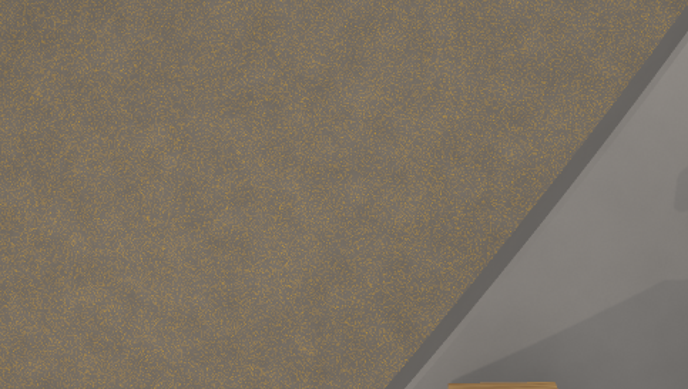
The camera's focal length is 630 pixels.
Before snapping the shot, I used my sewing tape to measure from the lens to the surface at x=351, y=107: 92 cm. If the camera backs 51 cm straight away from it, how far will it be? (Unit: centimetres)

143

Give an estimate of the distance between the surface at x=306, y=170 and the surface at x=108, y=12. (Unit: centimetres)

41.8

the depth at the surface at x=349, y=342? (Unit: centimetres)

97.6

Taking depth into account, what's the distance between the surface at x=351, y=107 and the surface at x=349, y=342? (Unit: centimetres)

36.7

